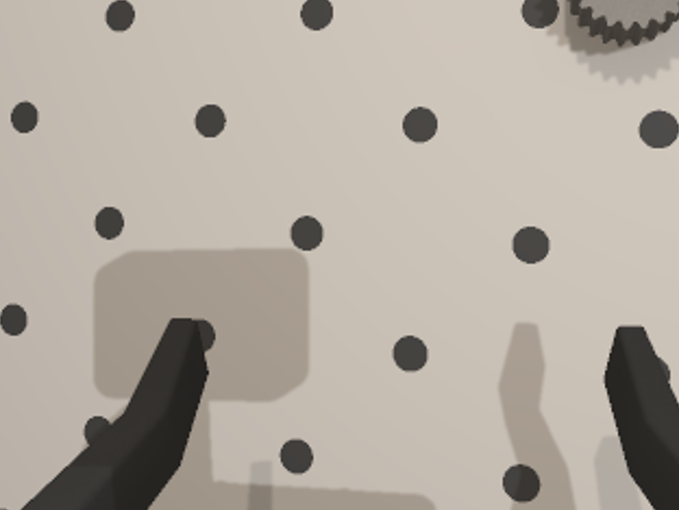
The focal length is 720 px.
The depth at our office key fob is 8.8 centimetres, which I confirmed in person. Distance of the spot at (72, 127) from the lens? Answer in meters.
0.243 metres
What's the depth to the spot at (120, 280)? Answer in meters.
0.241 metres
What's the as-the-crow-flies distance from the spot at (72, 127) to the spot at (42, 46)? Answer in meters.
0.03 metres
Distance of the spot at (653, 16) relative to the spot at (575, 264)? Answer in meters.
0.07 metres
